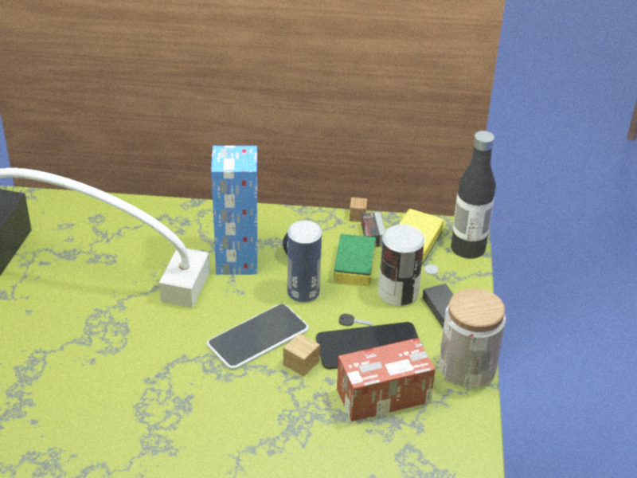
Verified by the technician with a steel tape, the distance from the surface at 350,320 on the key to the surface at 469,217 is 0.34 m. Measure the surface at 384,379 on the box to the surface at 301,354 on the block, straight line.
0.19 m
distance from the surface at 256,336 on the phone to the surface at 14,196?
0.62 m
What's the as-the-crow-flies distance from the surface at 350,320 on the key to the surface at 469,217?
0.34 m
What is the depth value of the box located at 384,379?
2.06 m
